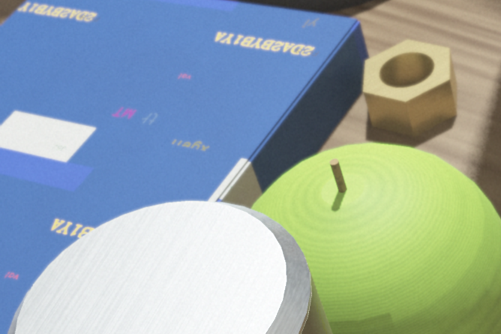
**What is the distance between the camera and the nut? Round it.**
0.46 m from the camera.

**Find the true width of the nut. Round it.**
Roughly 0.03 m.

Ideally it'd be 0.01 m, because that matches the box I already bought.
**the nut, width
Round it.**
Close to 0.03 m.

